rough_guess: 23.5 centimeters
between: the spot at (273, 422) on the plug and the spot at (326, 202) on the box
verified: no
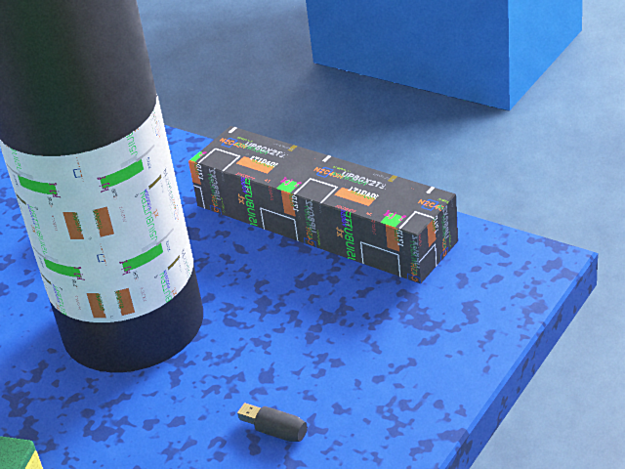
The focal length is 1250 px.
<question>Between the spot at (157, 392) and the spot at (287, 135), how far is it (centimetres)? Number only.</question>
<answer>141.5</answer>
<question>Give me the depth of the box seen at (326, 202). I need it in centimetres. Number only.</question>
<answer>77.5</answer>
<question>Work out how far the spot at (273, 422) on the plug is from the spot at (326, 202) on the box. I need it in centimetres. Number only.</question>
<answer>16.3</answer>
